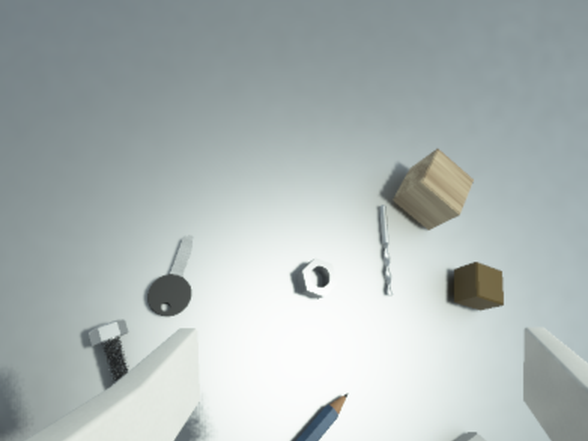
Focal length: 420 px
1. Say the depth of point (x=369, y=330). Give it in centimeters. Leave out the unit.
25.6
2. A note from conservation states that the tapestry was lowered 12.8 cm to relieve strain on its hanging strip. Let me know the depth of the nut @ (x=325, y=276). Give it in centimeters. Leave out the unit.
25.1
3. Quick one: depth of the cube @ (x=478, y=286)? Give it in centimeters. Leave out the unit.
26.7
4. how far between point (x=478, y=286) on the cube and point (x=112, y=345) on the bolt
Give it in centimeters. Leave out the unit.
20.8
